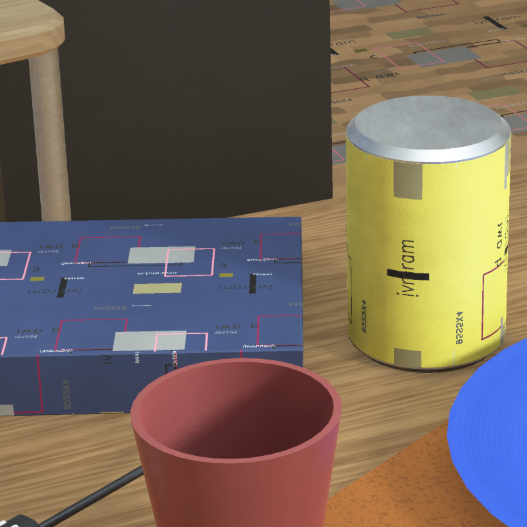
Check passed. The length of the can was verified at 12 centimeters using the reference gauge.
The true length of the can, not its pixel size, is 12 centimeters.
